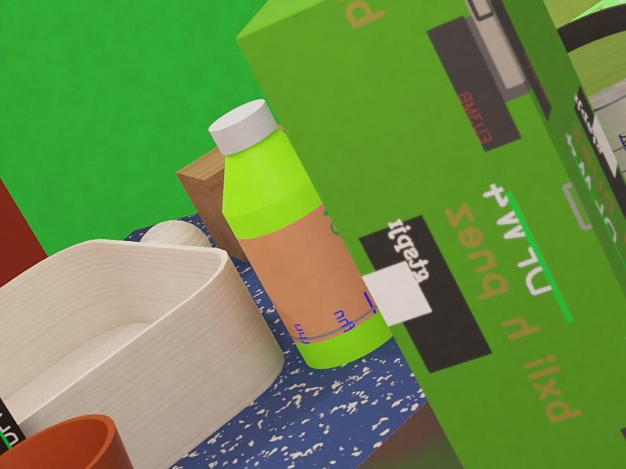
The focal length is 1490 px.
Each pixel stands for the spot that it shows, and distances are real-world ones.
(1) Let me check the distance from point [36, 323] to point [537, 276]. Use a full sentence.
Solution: The segment joining point [36, 323] and point [537, 276] has a length of 53.1 centimetres.
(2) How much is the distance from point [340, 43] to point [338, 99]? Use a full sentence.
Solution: Point [340, 43] and point [338, 99] are 1.7 centimetres apart.
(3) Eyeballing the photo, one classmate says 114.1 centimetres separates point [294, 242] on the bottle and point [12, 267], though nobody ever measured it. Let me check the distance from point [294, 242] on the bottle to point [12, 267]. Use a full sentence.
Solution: The distance from point [294, 242] on the bottle to point [12, 267] is 54.6 centimetres.
